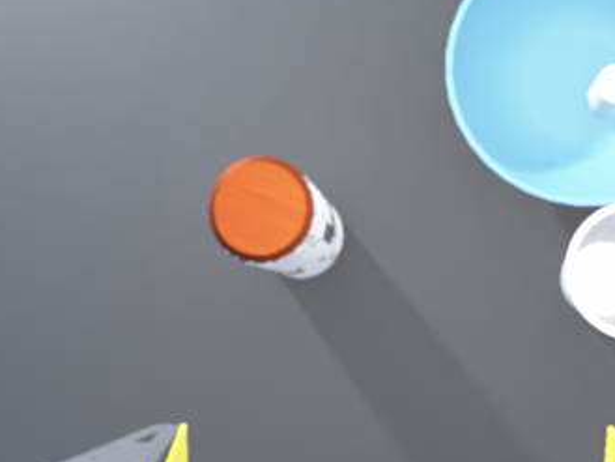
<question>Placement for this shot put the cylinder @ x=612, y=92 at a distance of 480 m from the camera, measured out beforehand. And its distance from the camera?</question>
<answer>About 484 mm, going by the photo. Is 480 m a typo?</answer>
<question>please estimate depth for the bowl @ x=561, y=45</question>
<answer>531 mm</answer>
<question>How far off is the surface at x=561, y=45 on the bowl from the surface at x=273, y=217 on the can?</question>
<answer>237 mm</answer>
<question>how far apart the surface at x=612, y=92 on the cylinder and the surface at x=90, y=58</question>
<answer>336 mm</answer>
